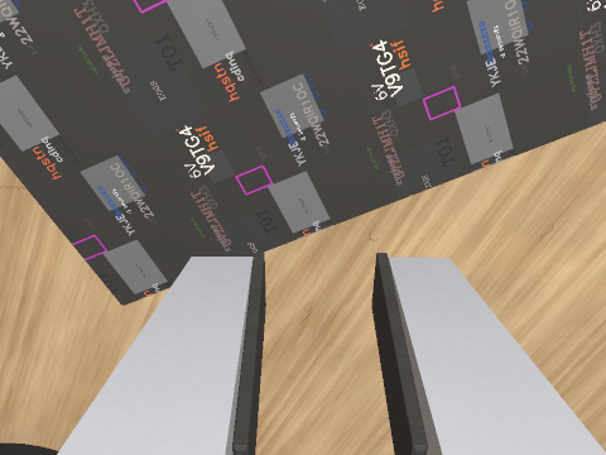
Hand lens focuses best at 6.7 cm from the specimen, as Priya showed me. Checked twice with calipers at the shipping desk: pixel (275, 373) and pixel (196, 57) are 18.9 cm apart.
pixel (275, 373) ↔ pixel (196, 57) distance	18.9 cm
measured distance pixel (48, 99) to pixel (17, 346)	15.6 cm
